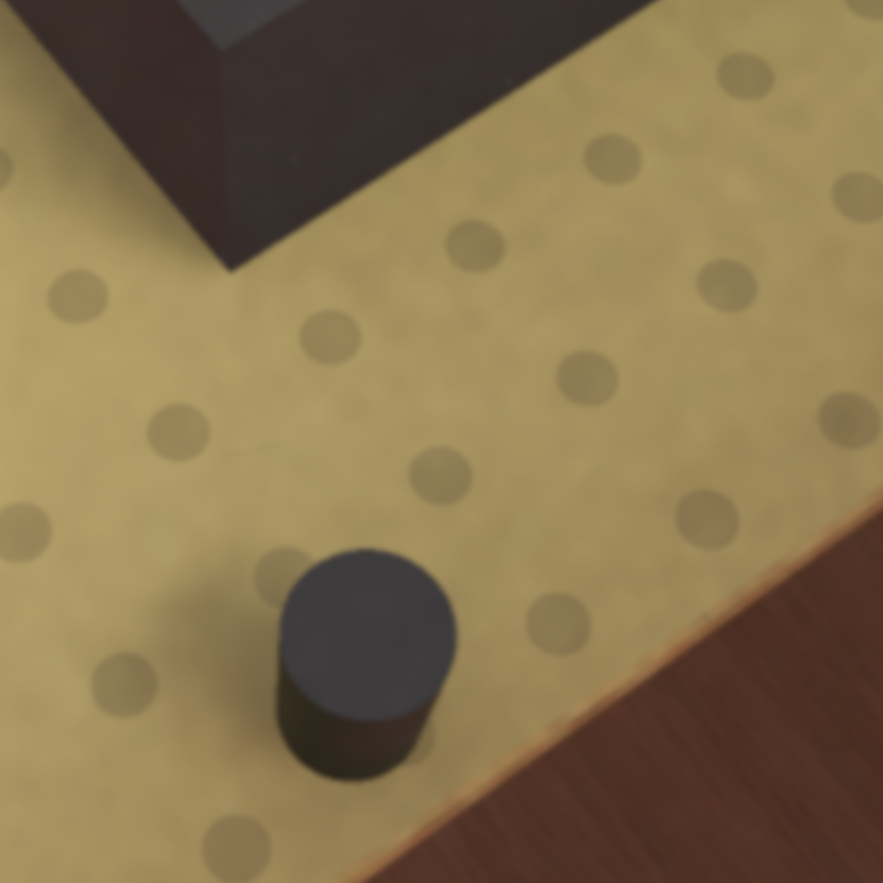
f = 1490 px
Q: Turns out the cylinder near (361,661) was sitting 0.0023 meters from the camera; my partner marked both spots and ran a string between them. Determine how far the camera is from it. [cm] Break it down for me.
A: 0.0023 meters can't be right, so I'll go by the picture.
Real size ≈ 2.8 cm
Edges: (279, 627), (436, 700)
Apparent size = √((436 − 279)² + (700 − 627)²) = 173 px
Depth = focal length × real size ÷ apparent size = 1490 × 2.8 ÷ 173 = 24.1 cm
